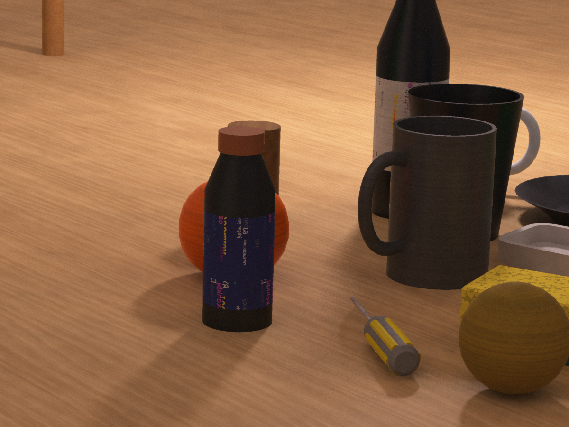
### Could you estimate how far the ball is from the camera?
1009 mm

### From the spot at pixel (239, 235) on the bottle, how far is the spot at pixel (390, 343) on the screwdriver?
128 mm

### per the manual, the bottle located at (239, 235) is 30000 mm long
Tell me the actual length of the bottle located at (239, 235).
I think there's been a mix-up: it looks like 134 mm, not 30000 mm.

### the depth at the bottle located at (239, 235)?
1128 mm

